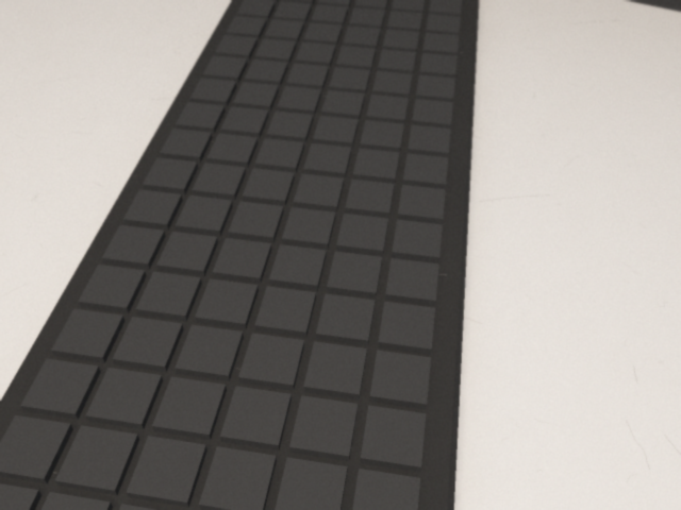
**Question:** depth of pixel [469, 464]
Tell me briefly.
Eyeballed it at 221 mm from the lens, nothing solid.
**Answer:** It's roughly 198 mm from the lens.

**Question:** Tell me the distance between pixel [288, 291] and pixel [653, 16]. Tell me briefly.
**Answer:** I get 288 mm.

